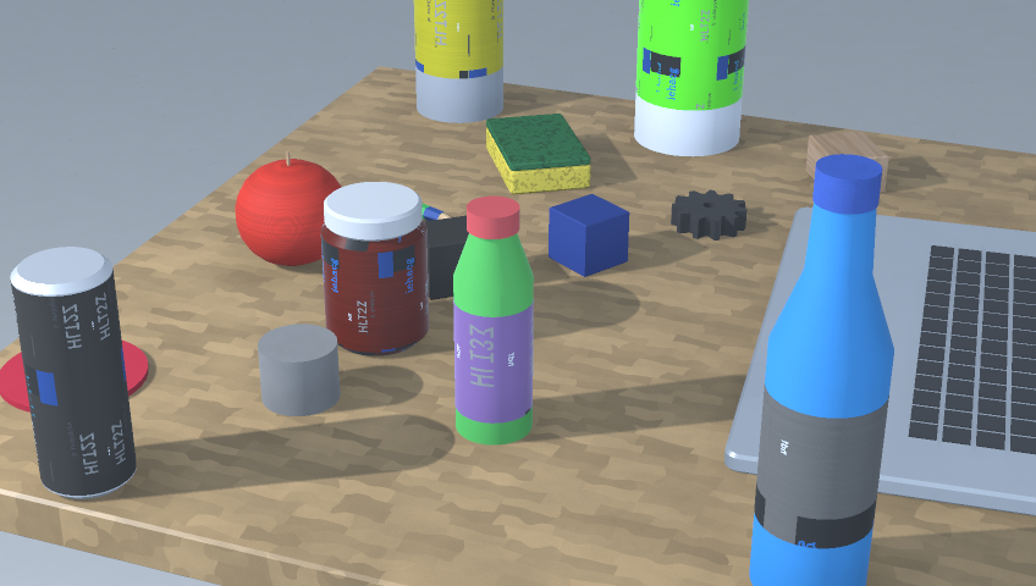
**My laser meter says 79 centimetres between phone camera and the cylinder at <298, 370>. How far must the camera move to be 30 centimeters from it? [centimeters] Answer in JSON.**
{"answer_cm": 49}

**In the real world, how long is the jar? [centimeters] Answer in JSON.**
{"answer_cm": 8.8}

